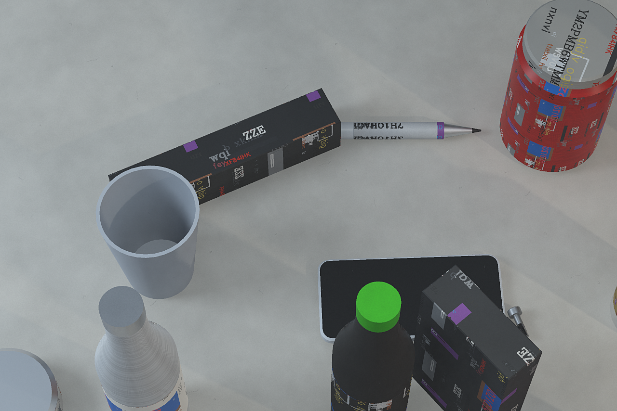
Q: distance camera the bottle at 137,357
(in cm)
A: 101.6
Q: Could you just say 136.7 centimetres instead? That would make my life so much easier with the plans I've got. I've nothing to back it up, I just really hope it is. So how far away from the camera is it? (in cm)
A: 101.6
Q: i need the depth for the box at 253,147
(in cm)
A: 124.7
